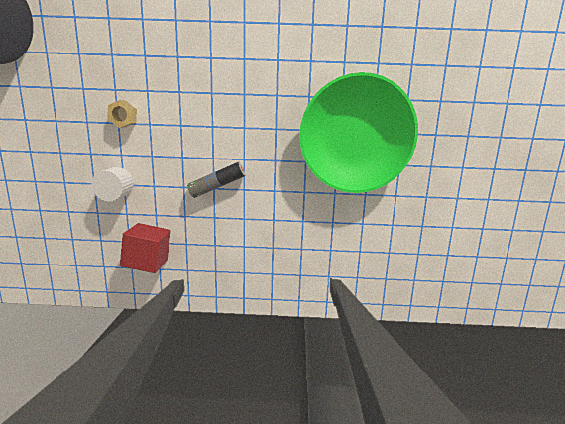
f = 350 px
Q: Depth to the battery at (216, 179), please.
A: Estimated at 15.5 in.
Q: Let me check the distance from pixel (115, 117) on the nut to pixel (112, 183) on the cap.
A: My estimate is 2.9 in.
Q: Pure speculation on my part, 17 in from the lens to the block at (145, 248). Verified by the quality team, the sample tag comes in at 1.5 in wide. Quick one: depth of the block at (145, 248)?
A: Roughly 15.6 in from the viewpoint.
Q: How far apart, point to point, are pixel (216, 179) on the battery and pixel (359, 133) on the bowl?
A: I'd say 6.6 in.
